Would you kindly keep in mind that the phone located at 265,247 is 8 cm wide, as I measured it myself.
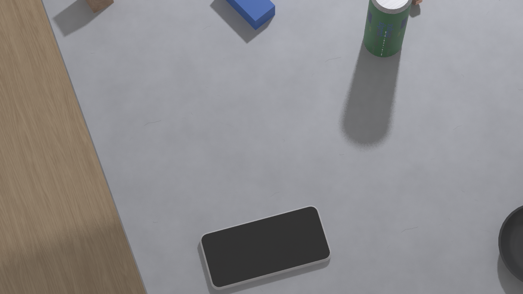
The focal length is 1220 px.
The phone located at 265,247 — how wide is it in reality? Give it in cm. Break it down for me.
Real size = 8.0 cm (your figure)
Answer: 8.0 cm
